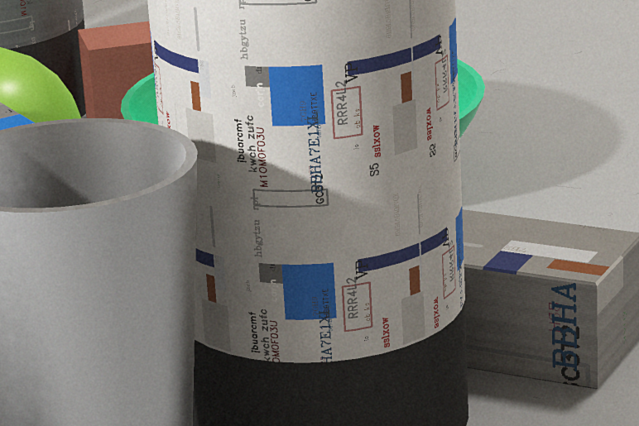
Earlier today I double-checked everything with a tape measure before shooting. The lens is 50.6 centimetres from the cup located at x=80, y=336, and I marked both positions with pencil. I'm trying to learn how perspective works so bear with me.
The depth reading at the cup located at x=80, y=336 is 50.6 centimetres.
